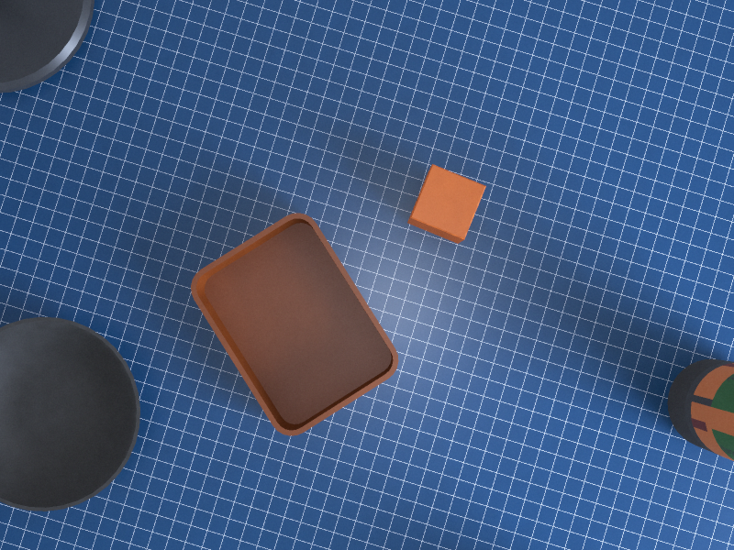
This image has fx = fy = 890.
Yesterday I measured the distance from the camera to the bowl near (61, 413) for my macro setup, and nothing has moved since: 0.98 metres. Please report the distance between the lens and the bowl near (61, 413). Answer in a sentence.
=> The distance between the lens and the bowl near (61, 413) is 0.98 metres.
